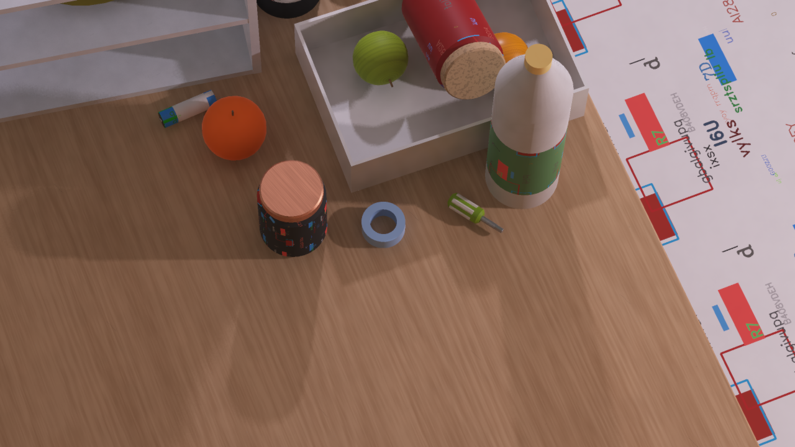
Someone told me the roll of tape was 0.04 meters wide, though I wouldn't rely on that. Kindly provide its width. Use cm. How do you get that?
Depth ≈ 300.7 cm
Opposite edges: (361, 225), (404, 225)
Apparent size = 404 - 361 = 43 px
Focal length ≈ 2550 px
Actual size = depth * apparent size / focal length = 300.7 * 43 / 2550 = 5.1 cm
